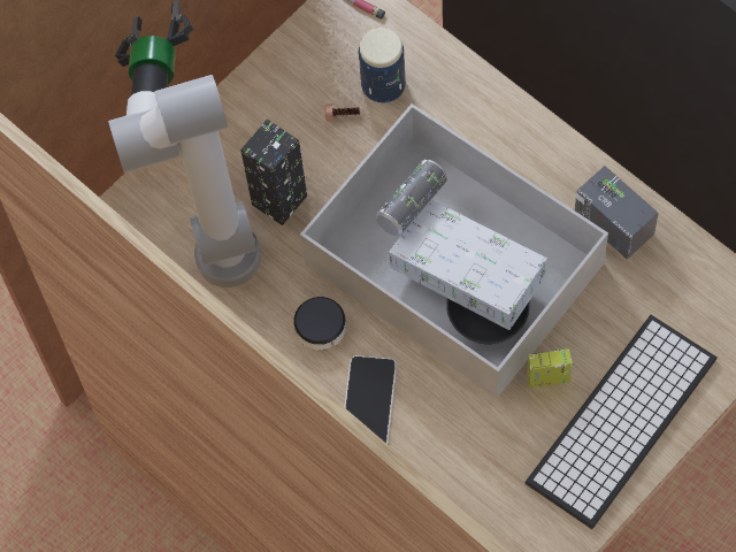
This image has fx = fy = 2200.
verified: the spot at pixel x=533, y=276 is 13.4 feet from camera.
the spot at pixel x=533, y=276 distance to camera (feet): 13.4
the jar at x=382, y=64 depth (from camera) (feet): 13.9
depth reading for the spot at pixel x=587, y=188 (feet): 13.7
